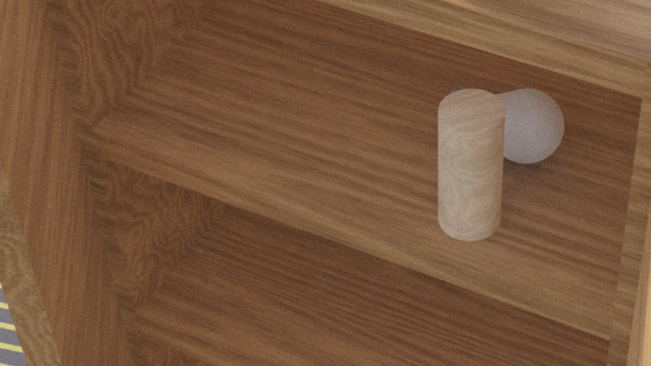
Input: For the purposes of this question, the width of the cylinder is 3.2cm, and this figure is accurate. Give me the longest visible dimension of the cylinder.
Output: roughly 8.2cm
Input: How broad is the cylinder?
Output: 3.2cm
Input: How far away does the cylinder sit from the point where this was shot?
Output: roughly 71.5cm
